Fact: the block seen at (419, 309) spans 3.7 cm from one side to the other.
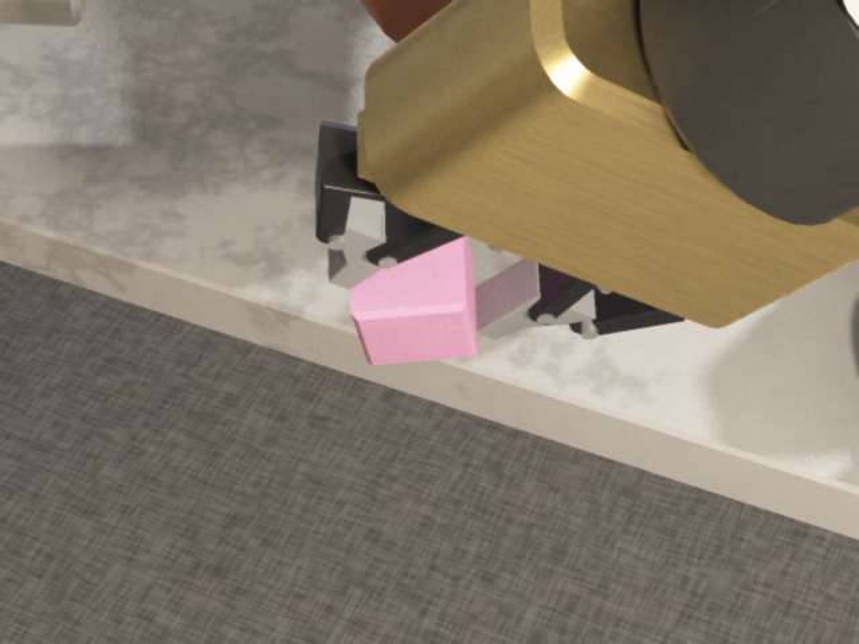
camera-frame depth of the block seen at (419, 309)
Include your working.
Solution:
True span = 3.7 cm (given)
Edges: (350, 306), (474, 296)
Span in pixels = √((474 - 350)² + (306 - 296)²) = 124 px
Focal length ≈ 2040 px
Depth = focal length × true span / span in pixels = 2040 × 3.7 / 124 = 60.9 cm
